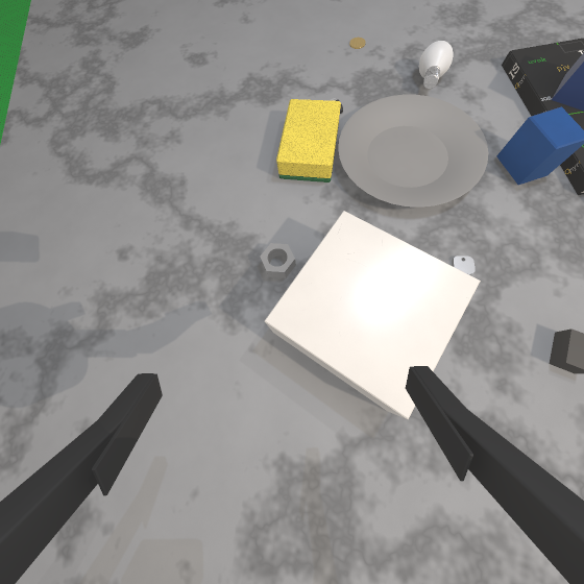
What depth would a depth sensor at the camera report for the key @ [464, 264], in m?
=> Measured from the camera, the key @ [464, 264] is 0.272 metres away.
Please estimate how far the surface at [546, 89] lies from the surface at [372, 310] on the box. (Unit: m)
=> Between the surface at [372, 310] on the box and the surface at [546, 89], the distance is 0.371 metres.
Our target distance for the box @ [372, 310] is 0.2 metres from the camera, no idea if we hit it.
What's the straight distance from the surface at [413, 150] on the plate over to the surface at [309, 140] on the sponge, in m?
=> Taking depth into account, the surface at [413, 150] on the plate and the surface at [309, 140] on the sponge are 0.128 metres apart.
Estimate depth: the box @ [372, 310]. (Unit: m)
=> The box @ [372, 310] sits 0.211 metres from the camera.
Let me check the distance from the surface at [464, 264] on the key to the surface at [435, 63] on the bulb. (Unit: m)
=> From the surface at [464, 264] on the key to the surface at [435, 63] on the bulb it is 0.262 metres.
